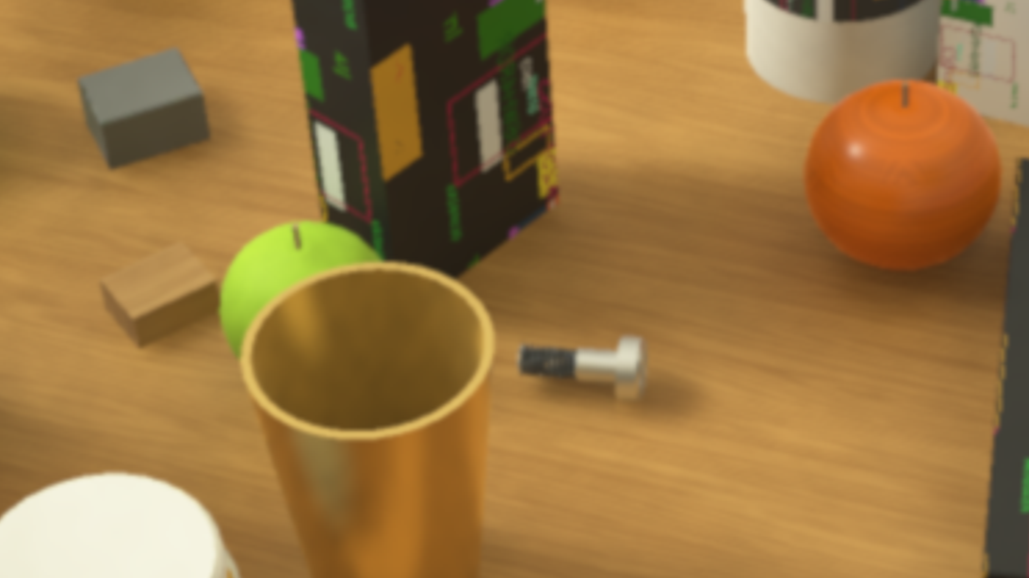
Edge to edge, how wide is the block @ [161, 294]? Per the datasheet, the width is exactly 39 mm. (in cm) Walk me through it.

Actual size = 3.9 cm, as given
No estimate is needed, so the answer is 3.9 cm.
